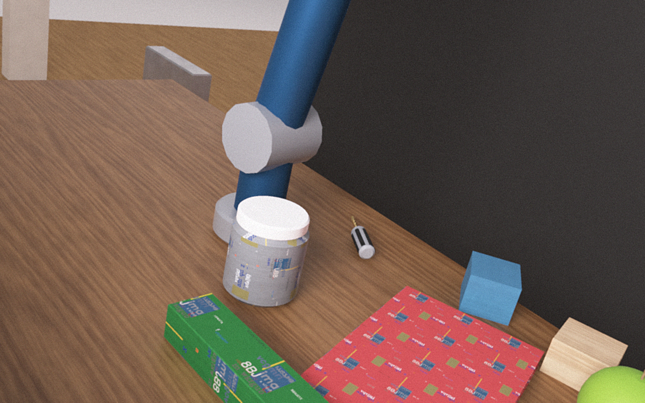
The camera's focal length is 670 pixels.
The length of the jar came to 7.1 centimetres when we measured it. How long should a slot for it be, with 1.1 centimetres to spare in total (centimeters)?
8.2 centimetres
